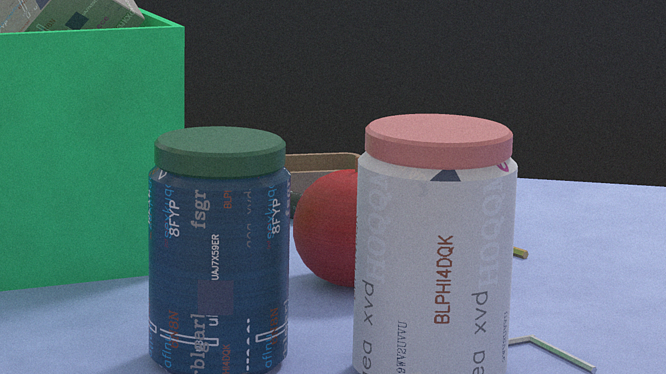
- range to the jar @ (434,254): 89.8 centimeters
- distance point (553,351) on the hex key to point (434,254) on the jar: 14 centimeters
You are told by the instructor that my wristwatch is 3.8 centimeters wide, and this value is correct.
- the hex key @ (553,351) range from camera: 99.6 centimeters
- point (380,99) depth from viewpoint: 161.1 centimeters
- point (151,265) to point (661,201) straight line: 56.7 centimeters
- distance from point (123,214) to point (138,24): 13.1 centimeters
